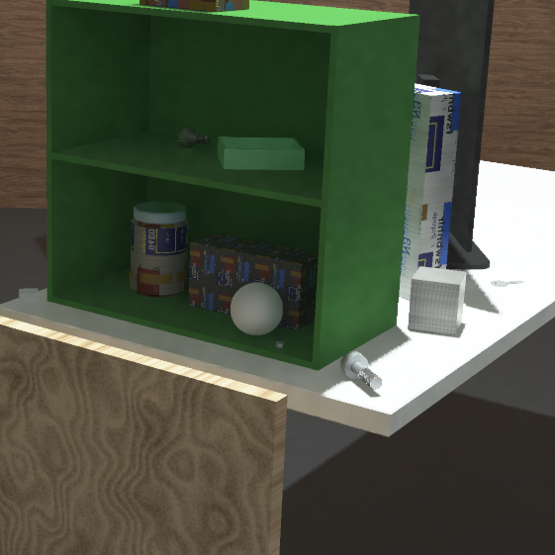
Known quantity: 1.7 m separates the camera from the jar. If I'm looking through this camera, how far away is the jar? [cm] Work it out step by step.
Distance = 170.0 cm (from the question)
No estimate is needed, so the answer is 170.0 cm.
